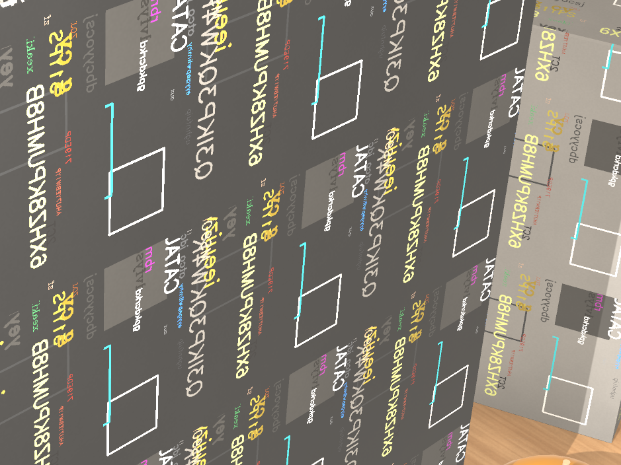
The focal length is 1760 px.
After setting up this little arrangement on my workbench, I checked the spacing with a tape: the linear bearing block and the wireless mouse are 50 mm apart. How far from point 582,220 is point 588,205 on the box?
7 mm
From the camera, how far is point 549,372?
711 mm
